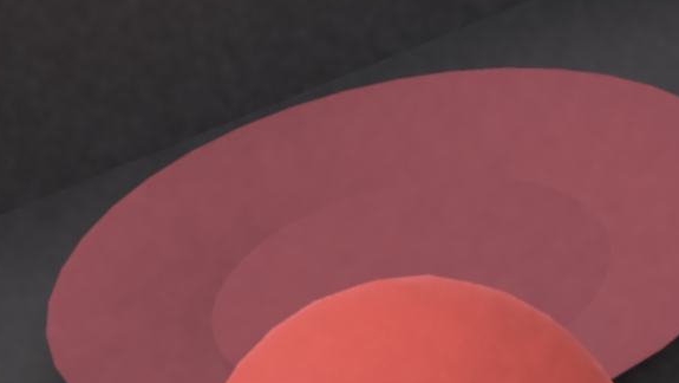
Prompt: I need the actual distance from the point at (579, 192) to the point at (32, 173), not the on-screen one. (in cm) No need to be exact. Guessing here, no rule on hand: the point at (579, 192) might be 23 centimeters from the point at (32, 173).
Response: 16 centimeters.

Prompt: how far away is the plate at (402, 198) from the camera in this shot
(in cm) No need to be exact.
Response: 61 centimeters.

